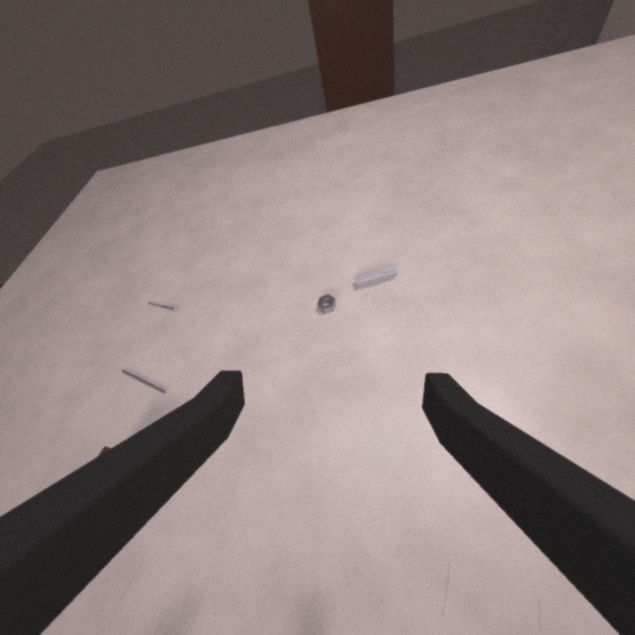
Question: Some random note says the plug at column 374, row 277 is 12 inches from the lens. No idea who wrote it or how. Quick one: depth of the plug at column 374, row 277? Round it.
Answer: roughly 14 inches

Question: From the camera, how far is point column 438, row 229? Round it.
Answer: roughly 15 inches

